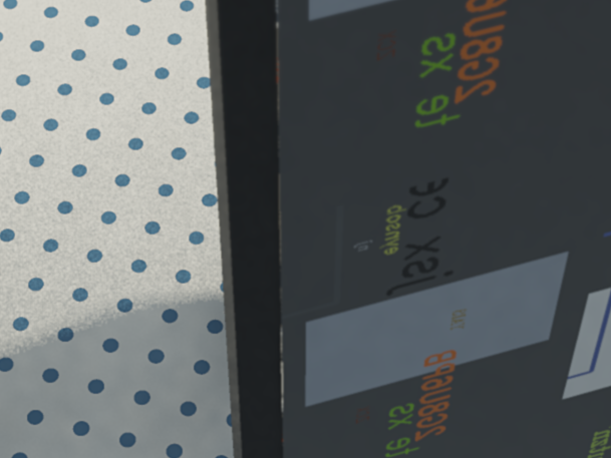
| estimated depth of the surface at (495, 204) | 372 mm |
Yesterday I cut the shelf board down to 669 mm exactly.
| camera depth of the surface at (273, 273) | 369 mm |
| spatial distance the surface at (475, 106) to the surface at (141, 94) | 441 mm |
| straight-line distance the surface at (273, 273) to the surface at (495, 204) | 42 mm |
